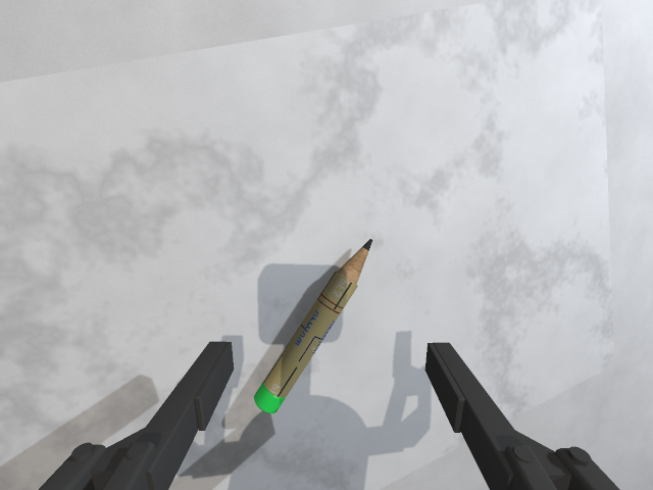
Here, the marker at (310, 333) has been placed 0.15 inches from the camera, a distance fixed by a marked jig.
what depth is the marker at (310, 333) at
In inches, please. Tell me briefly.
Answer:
Roughly 6.4 inches. The 0.15 inches figure must have the wrong number or unit.
